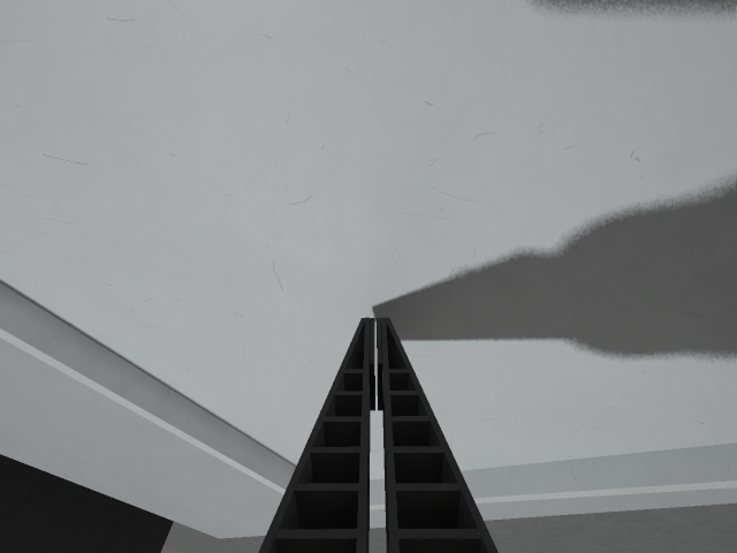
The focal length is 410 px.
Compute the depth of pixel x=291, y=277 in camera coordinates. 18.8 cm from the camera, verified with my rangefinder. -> 18.8 cm.
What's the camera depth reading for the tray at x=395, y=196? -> 15.1 cm.
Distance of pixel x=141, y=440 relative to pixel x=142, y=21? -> 36.2 cm.
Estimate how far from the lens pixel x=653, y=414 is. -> 22.6 cm.
